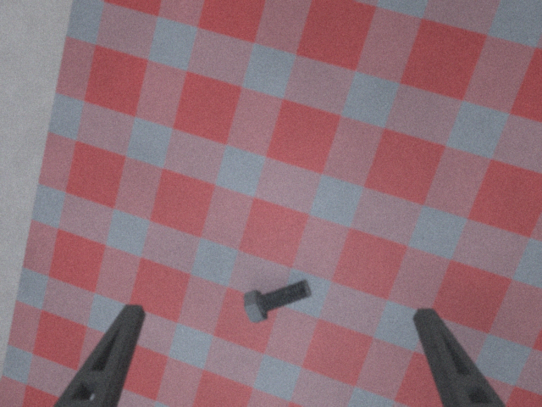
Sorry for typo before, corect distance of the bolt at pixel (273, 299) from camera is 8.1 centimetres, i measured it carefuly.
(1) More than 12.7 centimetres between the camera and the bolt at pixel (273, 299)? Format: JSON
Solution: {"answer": false}
